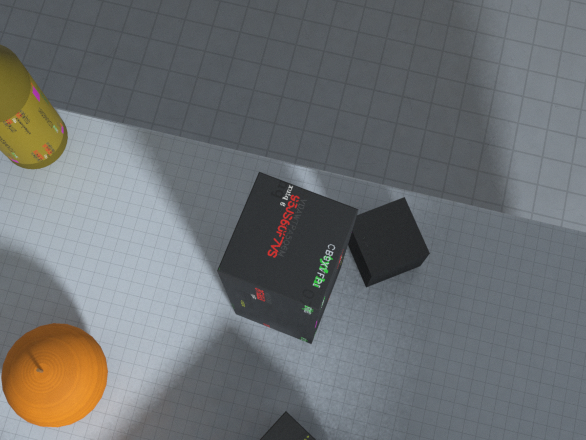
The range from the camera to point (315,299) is 52.1 centimetres.
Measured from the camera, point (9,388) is 63 centimetres away.
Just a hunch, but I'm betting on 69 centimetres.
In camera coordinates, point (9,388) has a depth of 63 centimetres.
